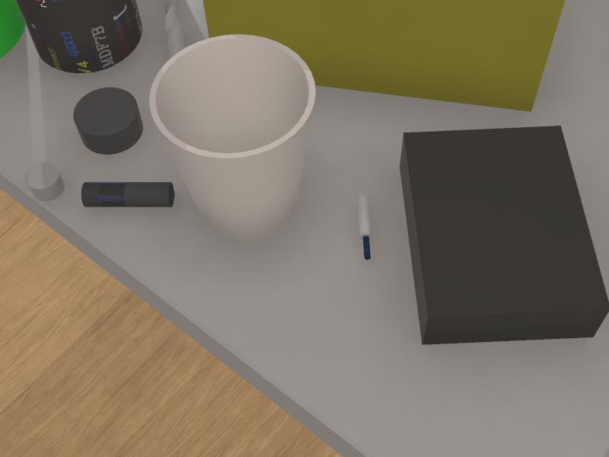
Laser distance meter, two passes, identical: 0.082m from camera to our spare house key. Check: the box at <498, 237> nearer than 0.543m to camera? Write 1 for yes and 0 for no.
1
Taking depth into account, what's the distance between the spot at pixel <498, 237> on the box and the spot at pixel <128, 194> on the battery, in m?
approx. 0.204m
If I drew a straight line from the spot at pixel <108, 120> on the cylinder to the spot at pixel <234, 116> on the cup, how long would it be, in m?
approx. 0.079m
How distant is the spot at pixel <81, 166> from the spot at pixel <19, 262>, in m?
approx. 0.901m
